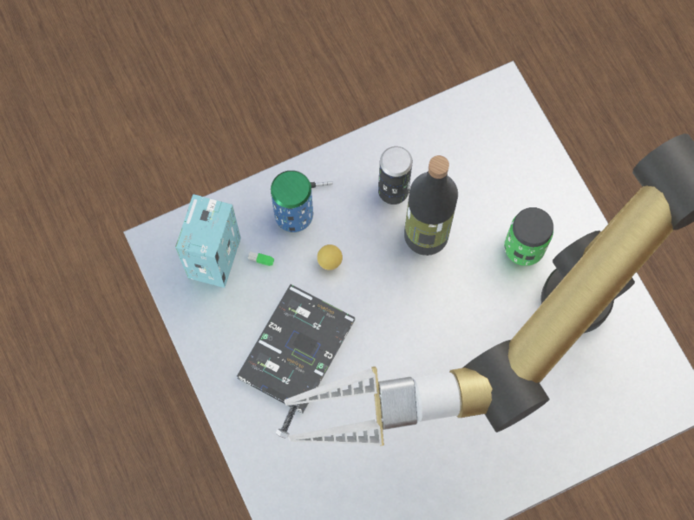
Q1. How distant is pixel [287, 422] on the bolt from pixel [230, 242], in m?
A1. ~0.44 m

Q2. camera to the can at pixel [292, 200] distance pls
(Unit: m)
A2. ~1.94 m

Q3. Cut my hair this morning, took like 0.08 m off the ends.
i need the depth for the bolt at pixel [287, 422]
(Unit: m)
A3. ~1.61 m

